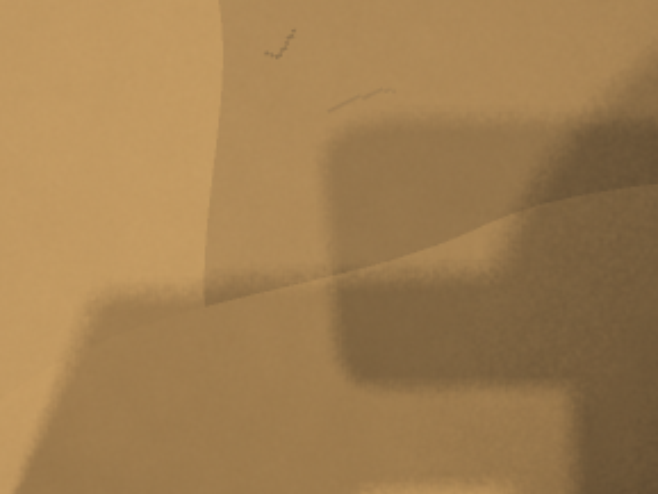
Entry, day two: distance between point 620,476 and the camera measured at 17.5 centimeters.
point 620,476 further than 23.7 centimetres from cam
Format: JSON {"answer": false}
